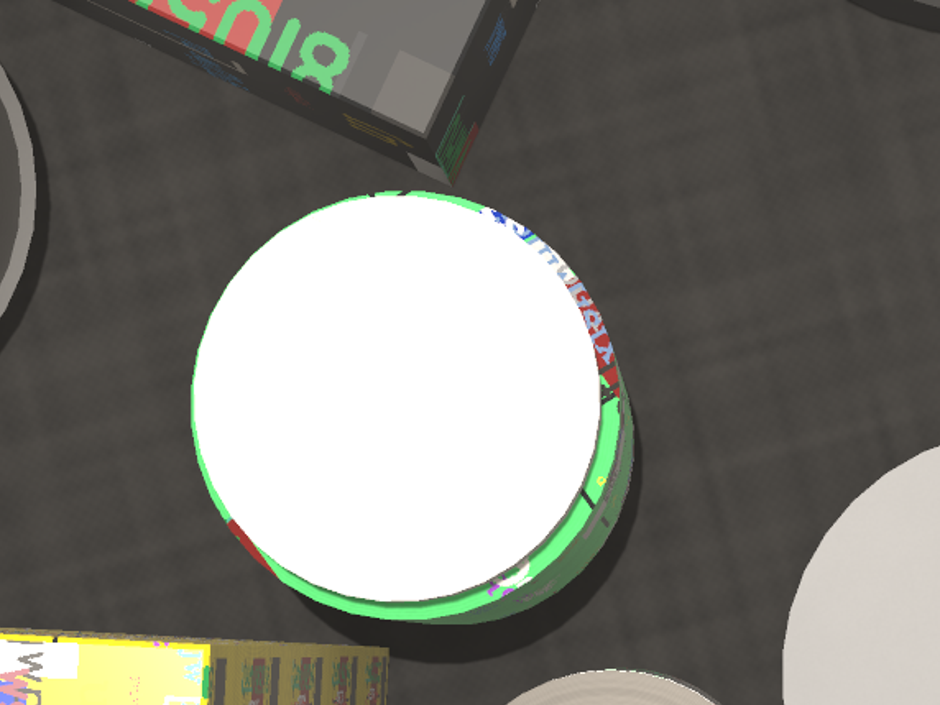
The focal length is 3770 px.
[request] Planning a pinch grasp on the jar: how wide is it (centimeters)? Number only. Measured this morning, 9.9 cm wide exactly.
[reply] 9.9
